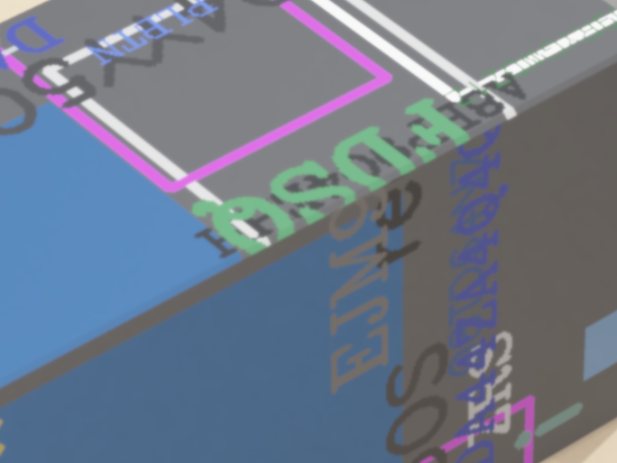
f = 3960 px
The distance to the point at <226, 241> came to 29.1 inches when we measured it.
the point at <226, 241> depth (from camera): 29.1 inches
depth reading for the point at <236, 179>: 29.7 inches
